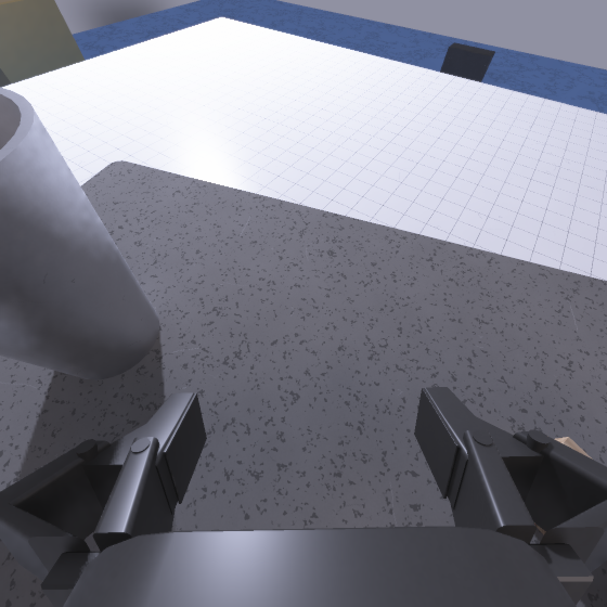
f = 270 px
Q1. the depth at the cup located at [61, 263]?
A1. 8.2 centimeters.

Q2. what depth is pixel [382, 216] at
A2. 20.6 centimeters.

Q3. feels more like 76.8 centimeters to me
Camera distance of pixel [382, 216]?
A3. 20.6 centimeters.

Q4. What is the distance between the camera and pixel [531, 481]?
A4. 7.5 centimeters.

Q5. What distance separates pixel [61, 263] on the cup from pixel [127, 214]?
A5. 14.2 centimeters.

